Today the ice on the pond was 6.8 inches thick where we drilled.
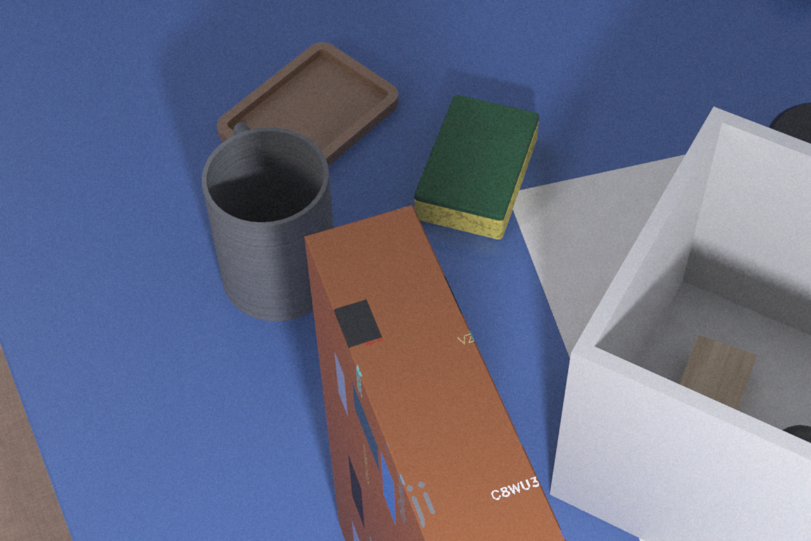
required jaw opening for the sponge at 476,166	2.7 inches
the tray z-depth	43.5 inches
